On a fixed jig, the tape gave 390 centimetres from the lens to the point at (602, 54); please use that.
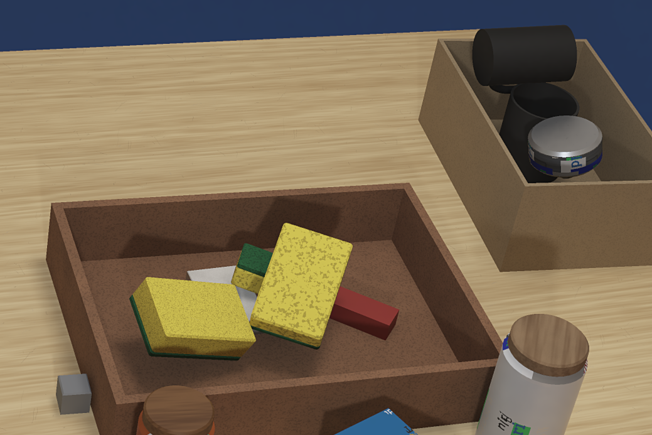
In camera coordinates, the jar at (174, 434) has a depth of 135 centimetres.
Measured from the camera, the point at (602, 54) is 390 centimetres away.
